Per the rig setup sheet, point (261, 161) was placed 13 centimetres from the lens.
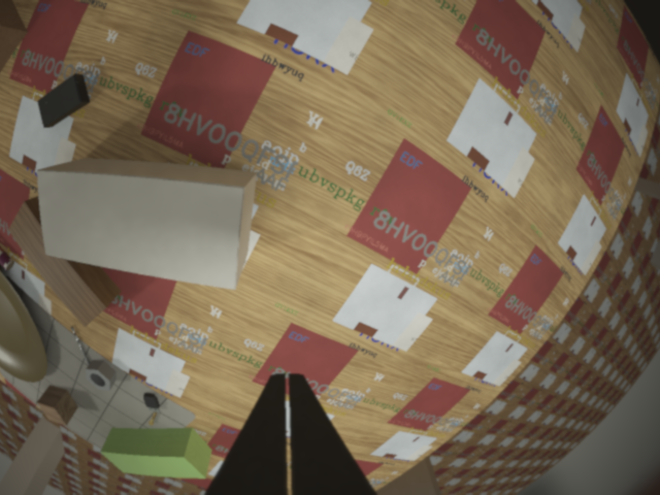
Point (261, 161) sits 13 centimetres from the camera.
